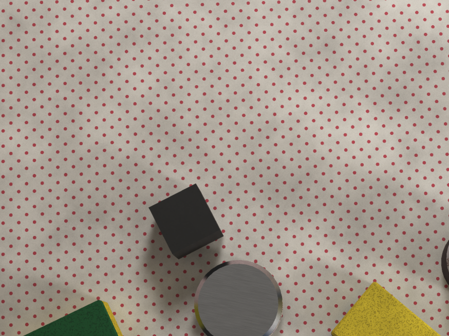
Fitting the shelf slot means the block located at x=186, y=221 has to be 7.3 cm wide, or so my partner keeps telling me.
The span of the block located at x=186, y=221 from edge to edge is 5.1 cm.
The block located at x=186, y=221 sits 100.7 cm from the camera.
